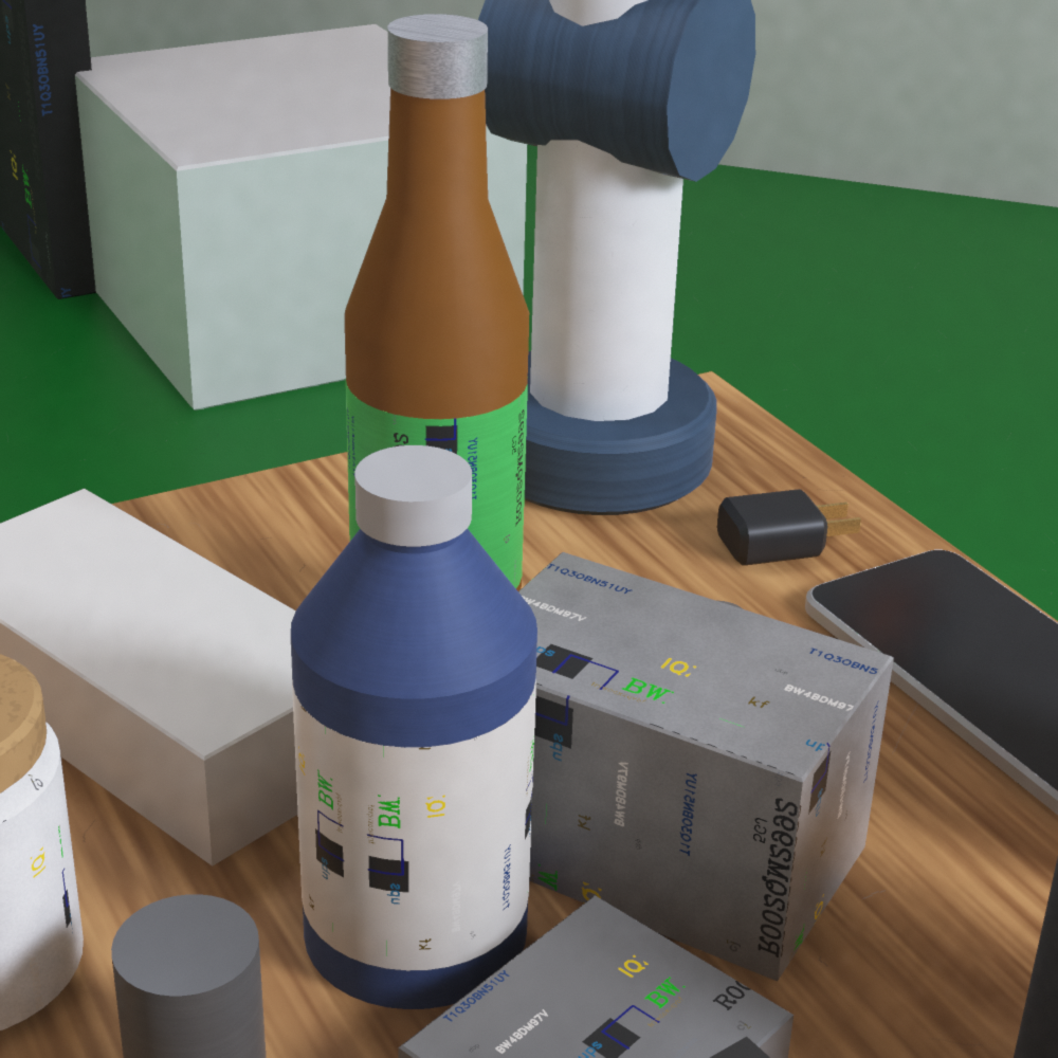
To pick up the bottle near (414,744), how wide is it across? Roughly 6.4 cm
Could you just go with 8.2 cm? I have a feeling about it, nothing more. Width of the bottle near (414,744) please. Roughly 6.4 cm
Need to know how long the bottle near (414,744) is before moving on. Roughly 16.2 cm
